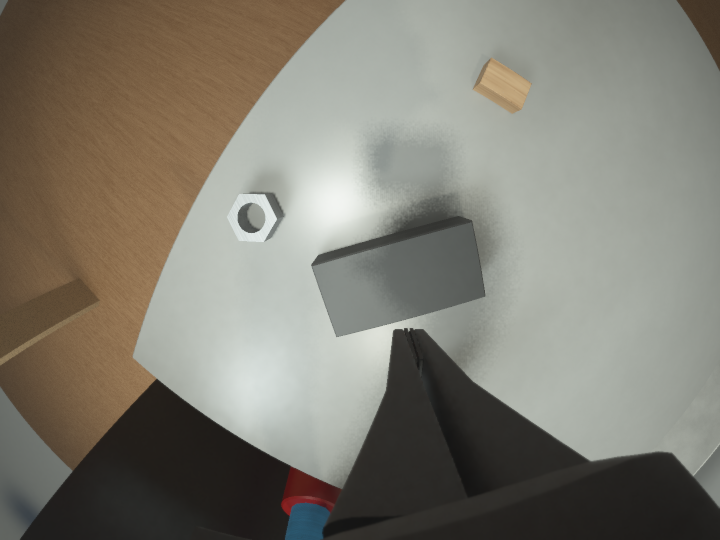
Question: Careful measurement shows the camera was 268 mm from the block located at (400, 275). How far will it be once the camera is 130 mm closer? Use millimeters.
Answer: 138

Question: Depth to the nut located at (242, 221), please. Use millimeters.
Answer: 289

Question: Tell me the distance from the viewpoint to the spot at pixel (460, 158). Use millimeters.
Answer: 280

